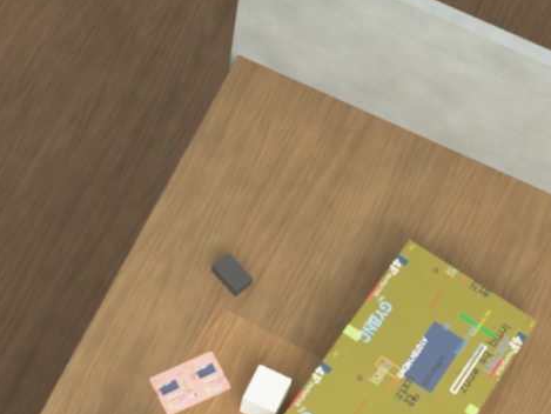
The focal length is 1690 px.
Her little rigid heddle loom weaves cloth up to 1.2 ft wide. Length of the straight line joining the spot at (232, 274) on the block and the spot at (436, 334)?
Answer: Around 0.9 ft
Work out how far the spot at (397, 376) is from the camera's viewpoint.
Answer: Around 6.7 ft
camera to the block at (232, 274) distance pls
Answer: Around 7 ft
